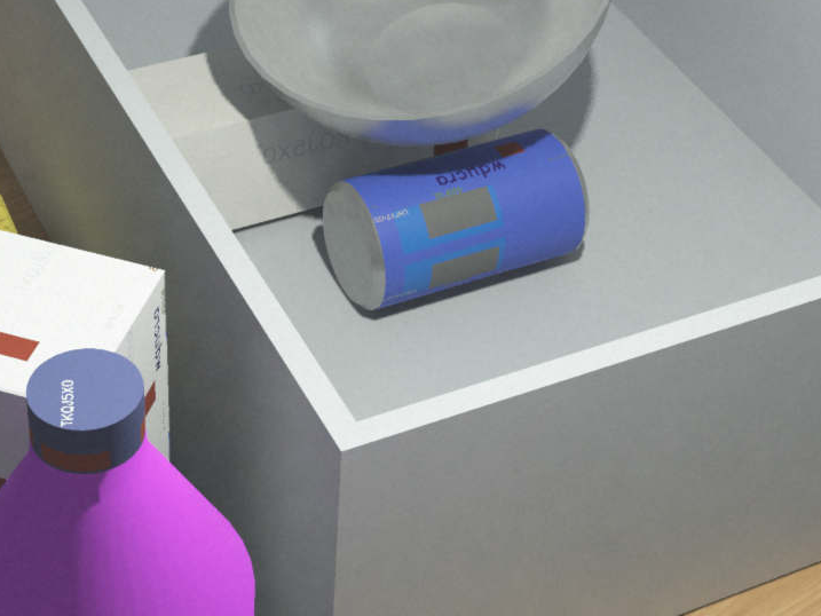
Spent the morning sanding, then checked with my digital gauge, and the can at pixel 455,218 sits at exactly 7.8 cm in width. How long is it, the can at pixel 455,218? About 16.1 cm
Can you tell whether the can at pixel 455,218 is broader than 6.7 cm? Yes
